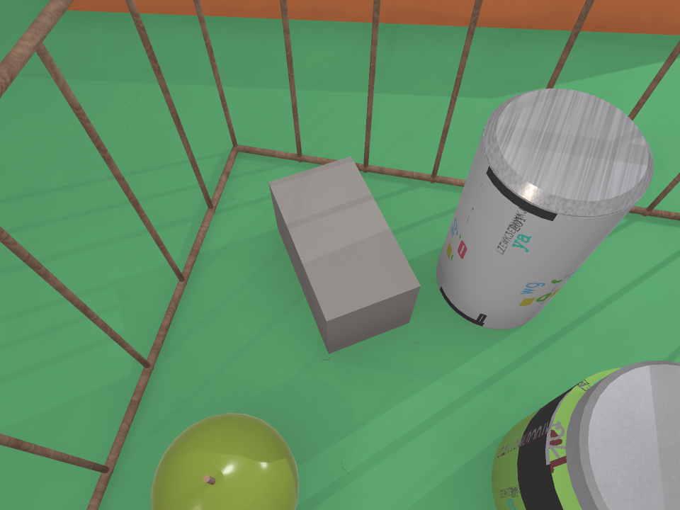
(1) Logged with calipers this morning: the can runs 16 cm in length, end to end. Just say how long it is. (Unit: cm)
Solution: 16 cm
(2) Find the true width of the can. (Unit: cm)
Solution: roughly 8.1 cm
